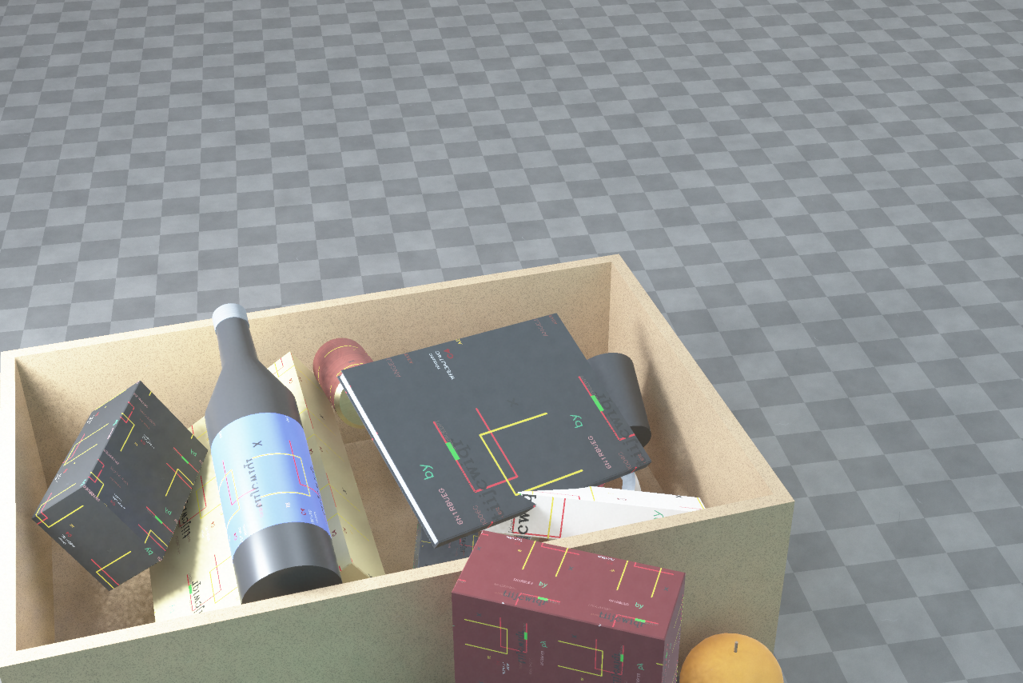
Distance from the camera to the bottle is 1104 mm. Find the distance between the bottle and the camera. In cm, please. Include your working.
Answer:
Distance = 110.4 cm (given)
There's nothing to calculate: the depth is 110.4 cm.
